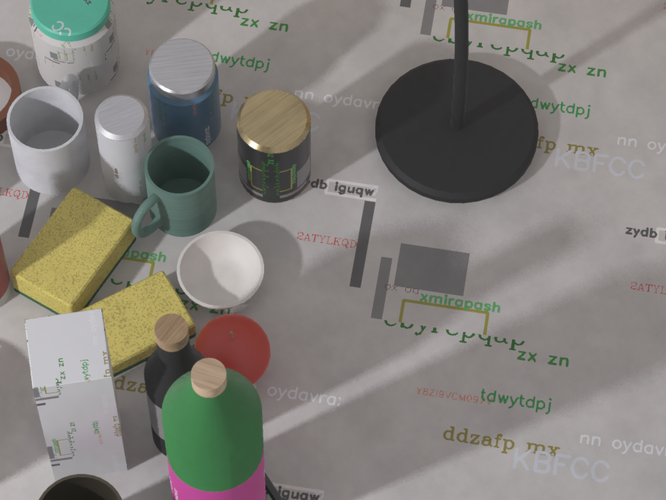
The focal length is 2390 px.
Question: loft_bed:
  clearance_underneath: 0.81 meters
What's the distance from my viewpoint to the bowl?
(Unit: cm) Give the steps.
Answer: Real size ≈ 8.6 cm
Edges: (177, 269), (263, 269)
Size in pixels = 263 - 177 = 86 px
Distance from the camera = focal length · real size / size in pixels = 2390 · 8.6 / 86 = 239.0 cm
